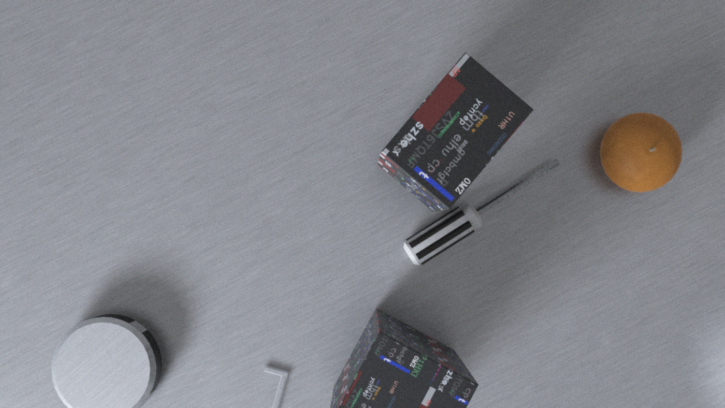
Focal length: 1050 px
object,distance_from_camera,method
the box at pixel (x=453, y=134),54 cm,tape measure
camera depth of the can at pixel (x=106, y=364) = 63.8 cm
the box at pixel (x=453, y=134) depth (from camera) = 54 cm
